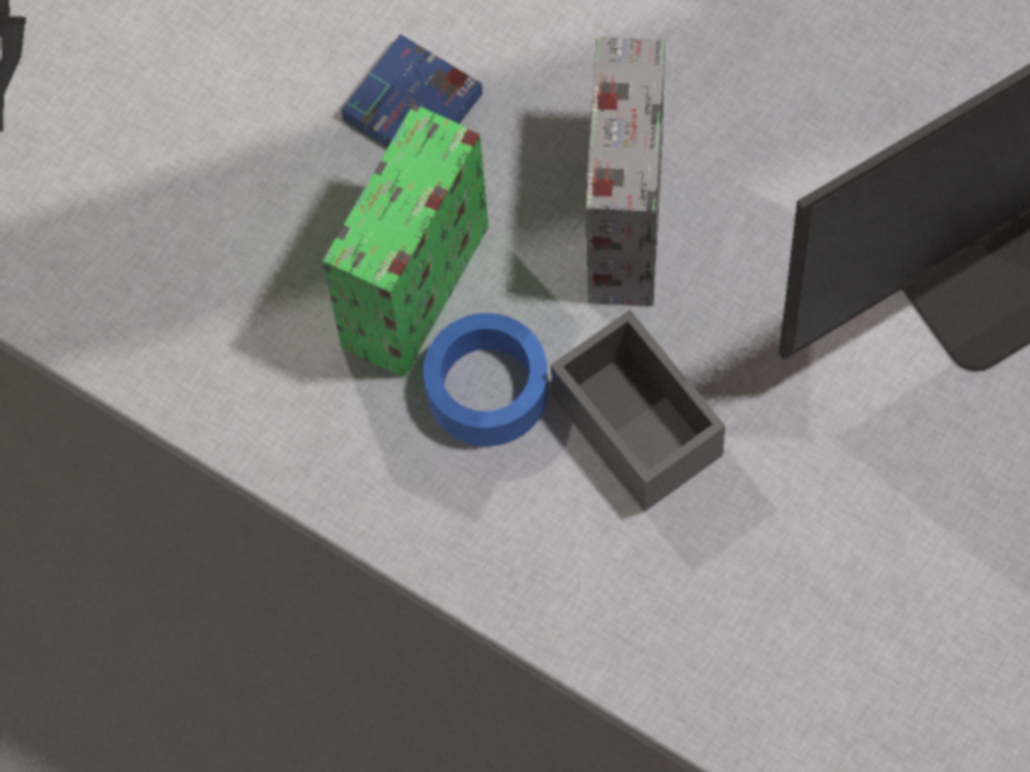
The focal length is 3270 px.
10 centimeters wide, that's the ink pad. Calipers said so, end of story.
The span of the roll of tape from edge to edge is 10 centimeters.
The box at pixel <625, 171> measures 6 centimeters across.
